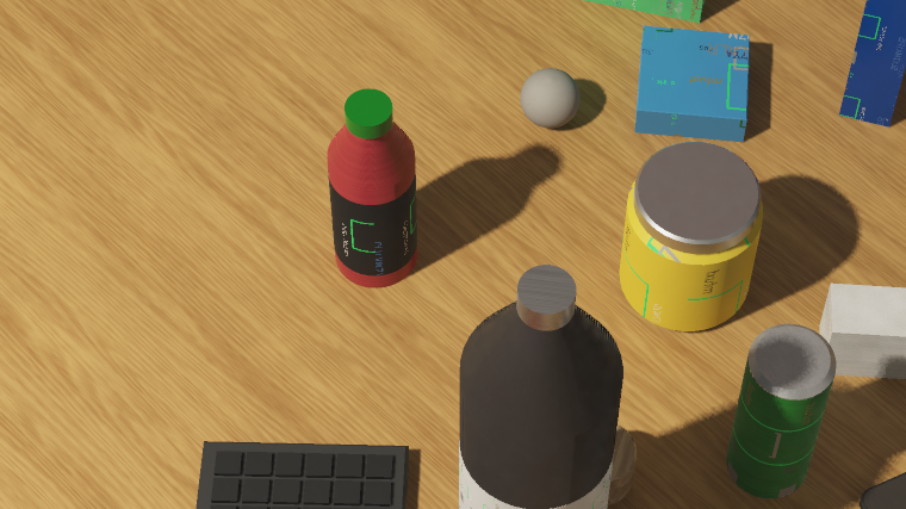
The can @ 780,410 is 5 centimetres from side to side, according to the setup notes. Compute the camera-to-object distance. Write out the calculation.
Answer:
True size = 5.0 cm, as given
Edges: (737, 401), (821, 421)
Size in pixels = √((821 − 737)² + (421 − 401)²) = 86 px
Focal length ≈ 2130 px
Distance from the camera = focal length × true size ÷ size in pixels = 2130 × 5.0 ÷ 86 = 123.8 cm
